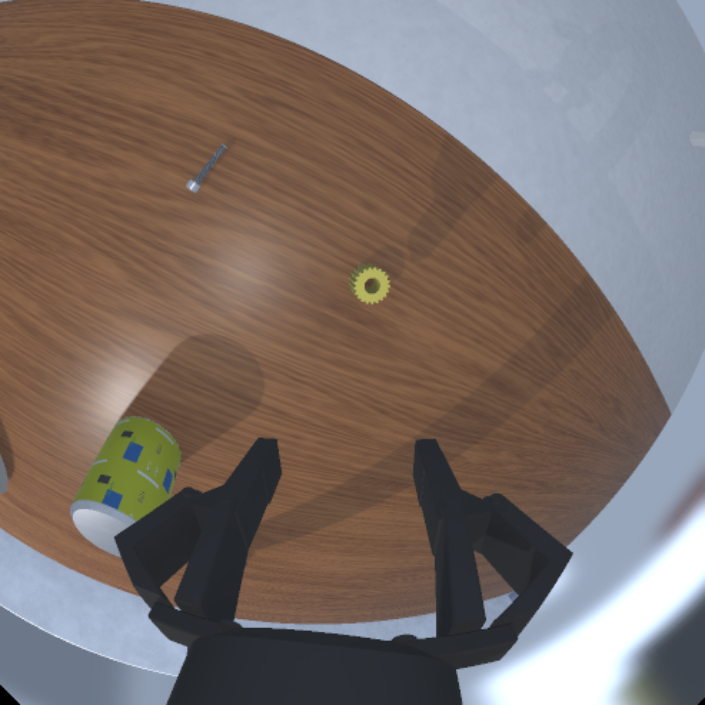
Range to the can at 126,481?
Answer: 0.17 m
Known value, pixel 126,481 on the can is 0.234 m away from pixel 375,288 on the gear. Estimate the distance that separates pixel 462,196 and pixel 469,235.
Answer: 0.033 m
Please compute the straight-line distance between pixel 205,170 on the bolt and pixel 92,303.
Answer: 0.14 m
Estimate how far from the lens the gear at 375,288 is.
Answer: 0.223 m
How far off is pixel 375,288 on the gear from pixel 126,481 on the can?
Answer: 0.234 m
